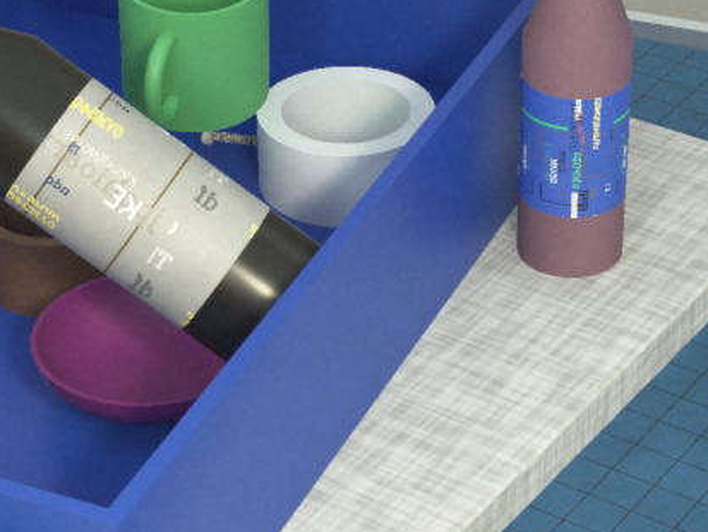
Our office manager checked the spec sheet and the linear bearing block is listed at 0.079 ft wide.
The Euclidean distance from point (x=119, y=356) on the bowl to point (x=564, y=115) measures 0.9 ft.
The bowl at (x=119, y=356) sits 4.6 ft from the camera.
